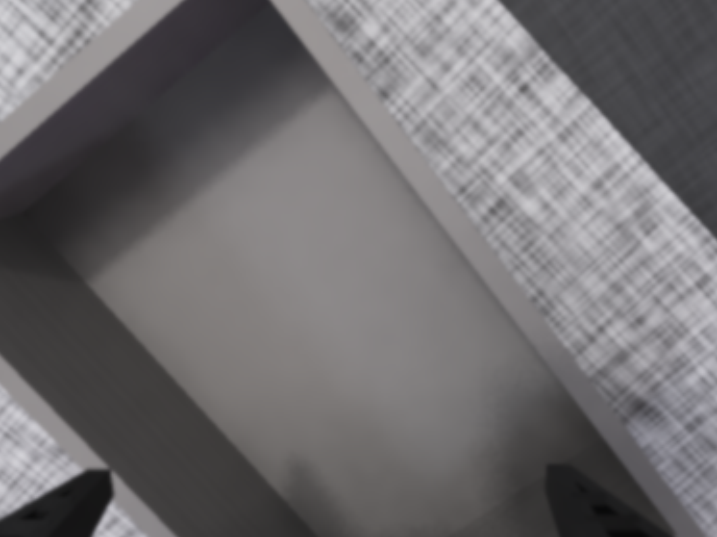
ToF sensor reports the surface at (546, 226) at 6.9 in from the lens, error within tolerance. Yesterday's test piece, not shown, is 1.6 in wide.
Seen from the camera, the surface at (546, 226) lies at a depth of 6.9 in.
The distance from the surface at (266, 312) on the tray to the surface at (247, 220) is 1.2 in.
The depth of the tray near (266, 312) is 7.2 in.
